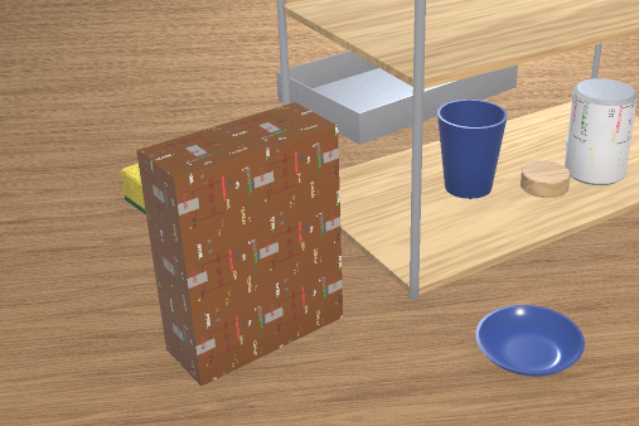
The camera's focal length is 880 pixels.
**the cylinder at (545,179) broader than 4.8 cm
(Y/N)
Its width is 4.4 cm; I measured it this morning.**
N

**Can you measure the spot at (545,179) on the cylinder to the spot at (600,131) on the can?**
~6.7 cm

